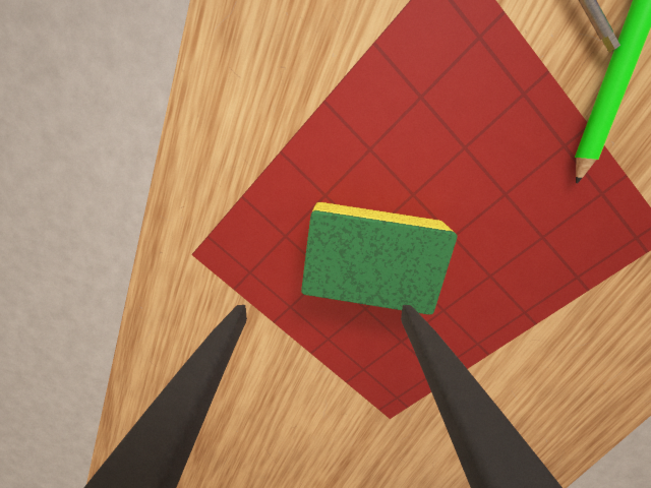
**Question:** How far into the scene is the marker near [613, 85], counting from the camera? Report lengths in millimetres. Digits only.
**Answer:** 190

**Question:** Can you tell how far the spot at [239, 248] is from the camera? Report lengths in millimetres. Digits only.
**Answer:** 262

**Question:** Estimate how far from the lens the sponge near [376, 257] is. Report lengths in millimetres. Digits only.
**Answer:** 217

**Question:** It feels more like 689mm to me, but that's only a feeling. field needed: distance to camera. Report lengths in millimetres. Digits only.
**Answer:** 217

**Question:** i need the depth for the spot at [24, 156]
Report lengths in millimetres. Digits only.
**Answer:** 1192

